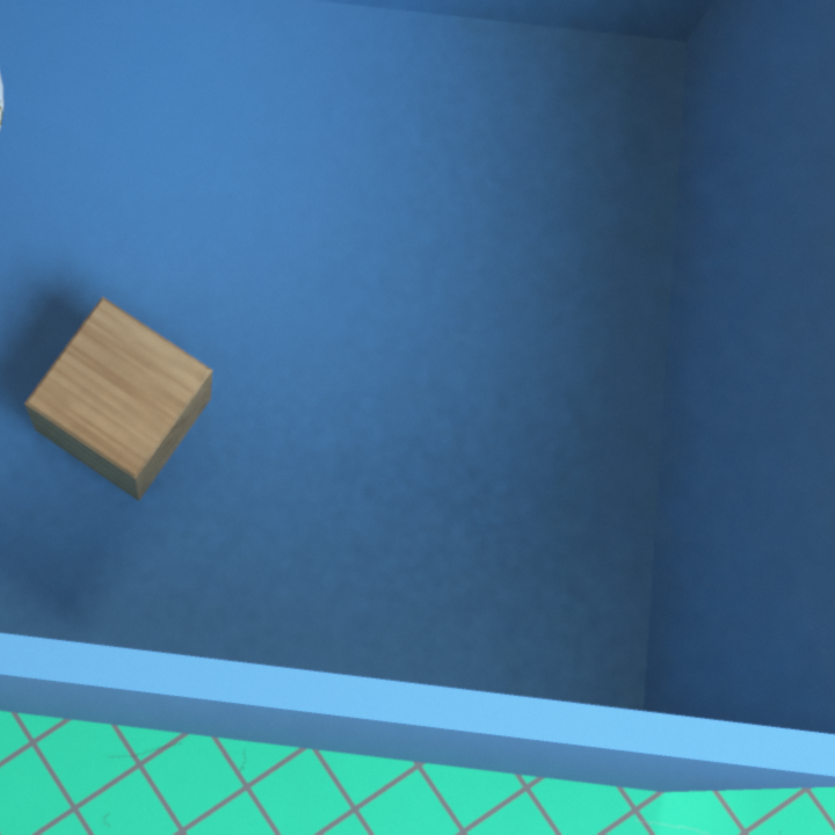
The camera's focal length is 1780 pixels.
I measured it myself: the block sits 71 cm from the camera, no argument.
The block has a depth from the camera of 71 cm.
